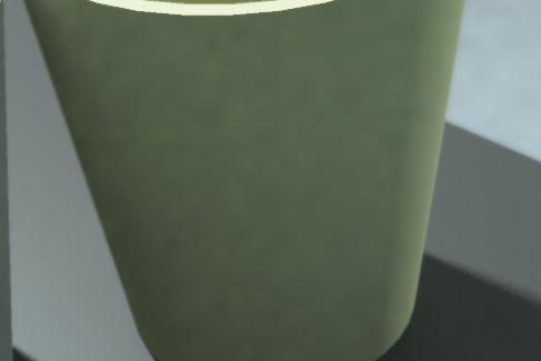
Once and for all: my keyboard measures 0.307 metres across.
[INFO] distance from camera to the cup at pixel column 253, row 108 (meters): 0.232
